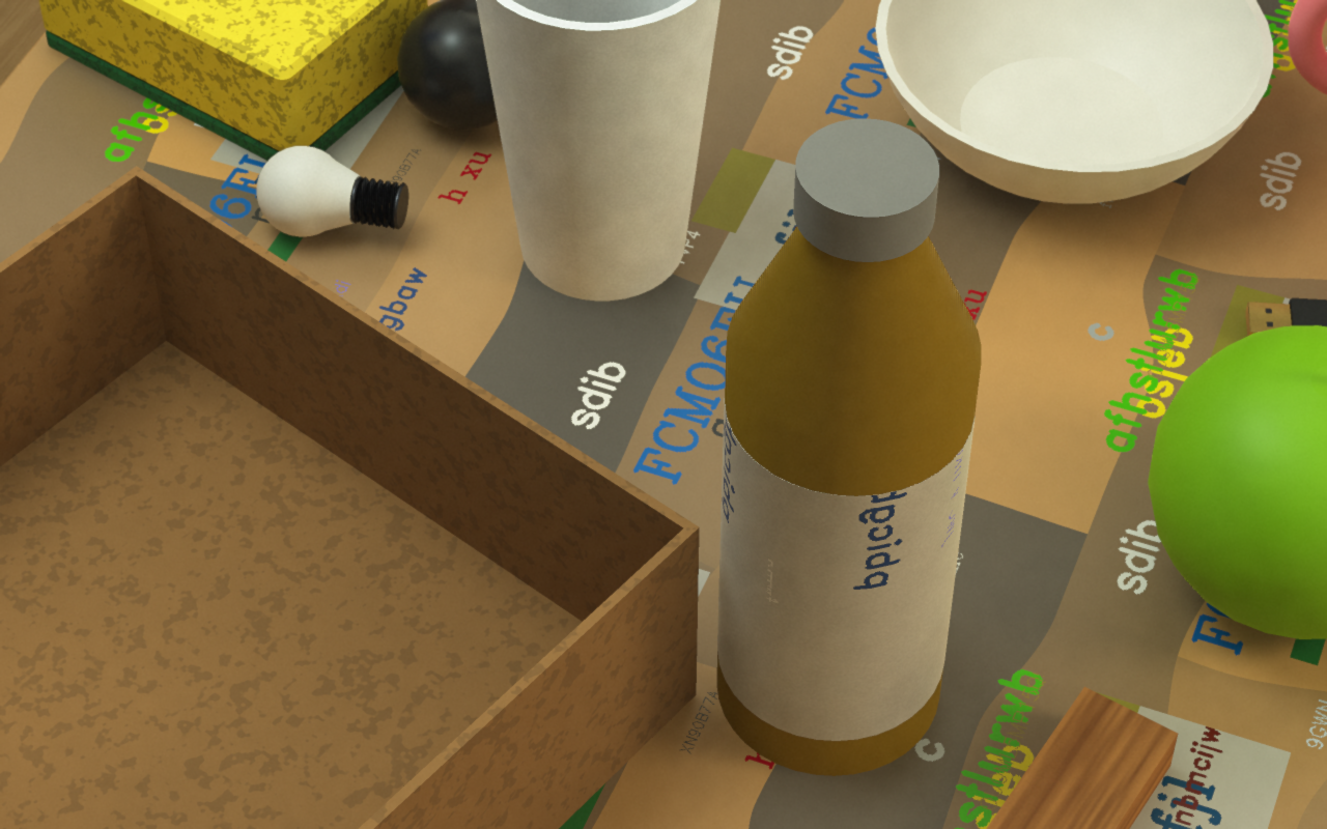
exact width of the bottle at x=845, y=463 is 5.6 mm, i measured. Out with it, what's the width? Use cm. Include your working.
5.6 mm can't be right, so I'll go by the picture.
Distance from the camera: about 64.9 cm
Edges: (722, 442), (970, 451)
Size in the image = sqrt((970 - 722)^2 + (451 - 442)^2) = 248 px
Focal length: about 2890 px
Real size = distance from the camera * size in the image / focal length = 64.9 * 248 / 2890 = 5.6 cm
